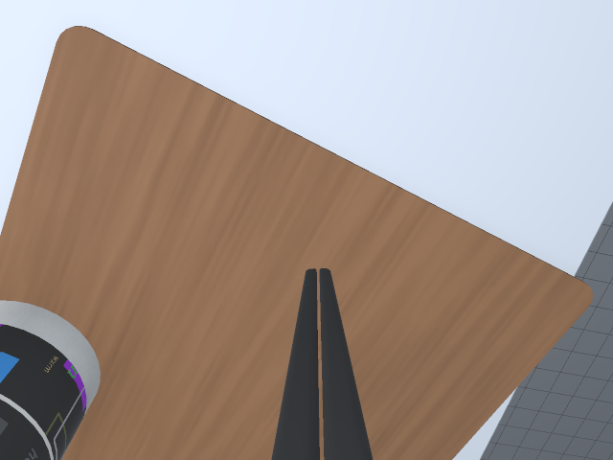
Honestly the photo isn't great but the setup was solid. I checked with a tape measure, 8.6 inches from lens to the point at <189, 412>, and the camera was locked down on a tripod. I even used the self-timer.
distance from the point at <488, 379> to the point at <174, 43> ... 7.3 inches
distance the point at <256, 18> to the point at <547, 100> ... 4 inches
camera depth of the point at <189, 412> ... 8.6 inches
